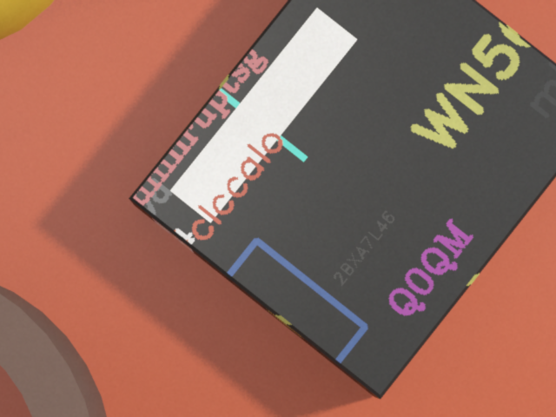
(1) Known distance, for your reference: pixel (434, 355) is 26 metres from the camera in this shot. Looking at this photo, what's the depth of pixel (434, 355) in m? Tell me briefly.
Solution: About 0.503 metres, going by the photo. Is 26 metres a typo?
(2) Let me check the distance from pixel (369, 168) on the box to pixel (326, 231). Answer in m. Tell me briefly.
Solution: ~0.018 metres
